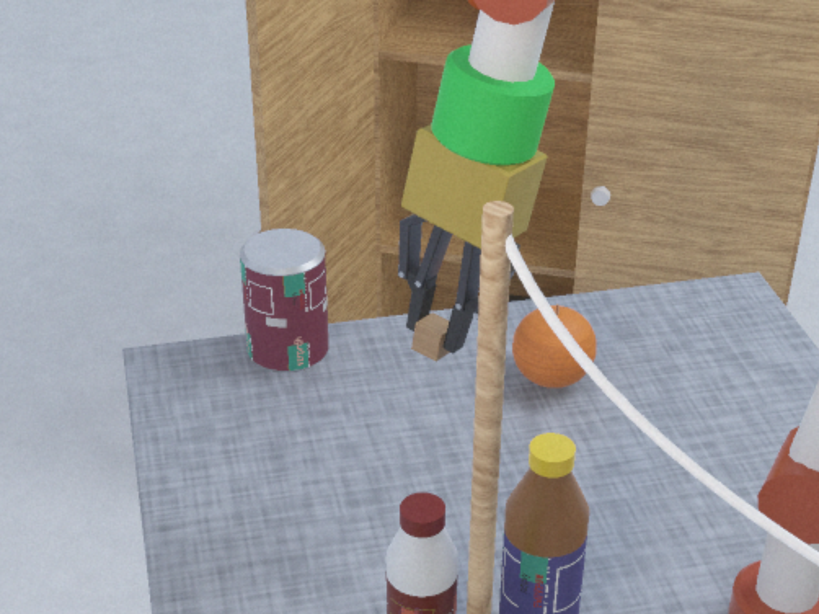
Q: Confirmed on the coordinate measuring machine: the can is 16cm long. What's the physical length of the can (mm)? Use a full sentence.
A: The overall length of the can works out to 160 millimetres.
